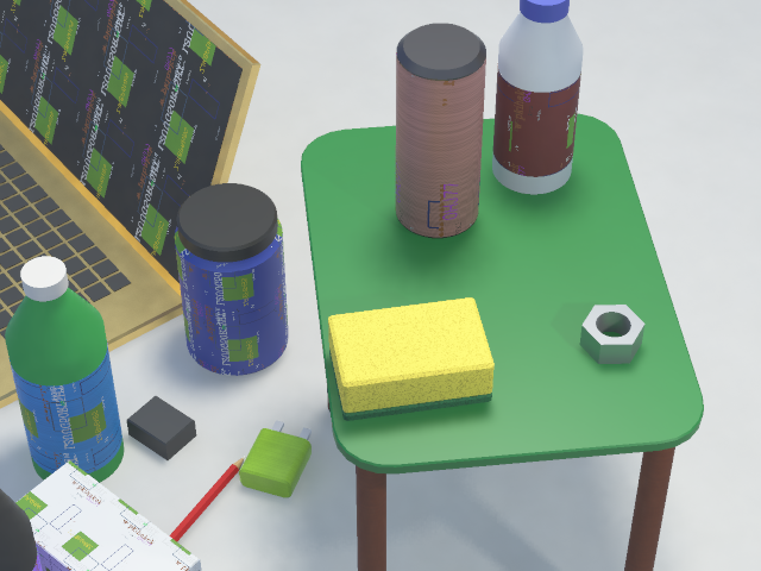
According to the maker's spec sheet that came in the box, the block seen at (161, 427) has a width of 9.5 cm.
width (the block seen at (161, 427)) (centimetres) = 9.5
